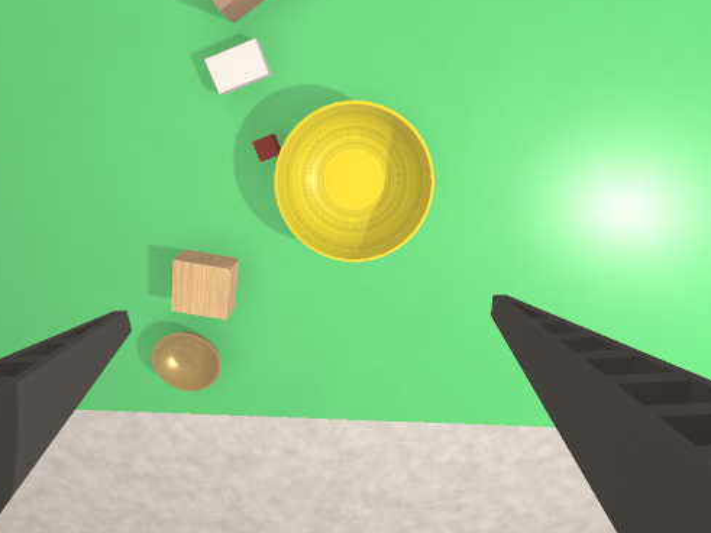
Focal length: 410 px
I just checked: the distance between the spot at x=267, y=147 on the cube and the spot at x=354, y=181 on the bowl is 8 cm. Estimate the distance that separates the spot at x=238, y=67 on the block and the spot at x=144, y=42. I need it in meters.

0.083 m

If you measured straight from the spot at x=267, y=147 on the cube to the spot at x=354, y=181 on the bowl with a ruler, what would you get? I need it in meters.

0.08 m

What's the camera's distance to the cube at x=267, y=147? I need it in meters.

0.34 m

